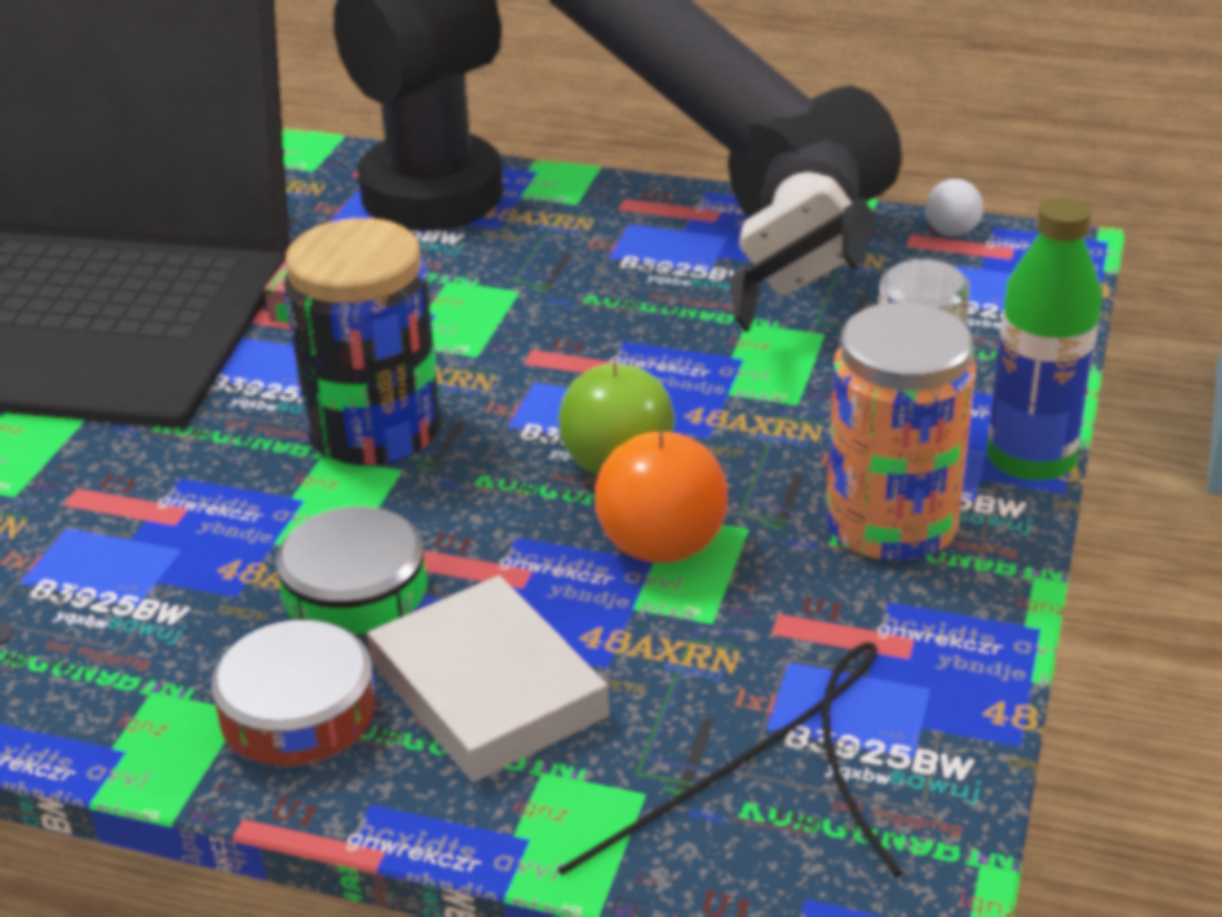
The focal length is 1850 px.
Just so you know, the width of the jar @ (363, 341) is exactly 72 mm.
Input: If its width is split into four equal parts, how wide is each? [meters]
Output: 0.018
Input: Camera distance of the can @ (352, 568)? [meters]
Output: 0.892
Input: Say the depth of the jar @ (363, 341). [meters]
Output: 0.956
